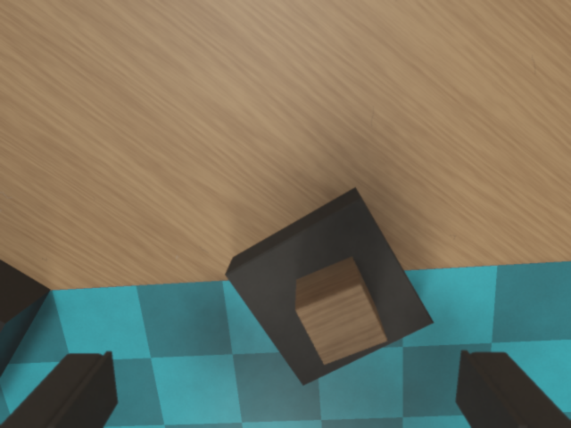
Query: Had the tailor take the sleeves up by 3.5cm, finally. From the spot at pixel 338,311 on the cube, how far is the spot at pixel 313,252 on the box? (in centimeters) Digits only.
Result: 3
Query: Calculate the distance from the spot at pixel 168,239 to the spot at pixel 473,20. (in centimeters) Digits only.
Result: 16.5
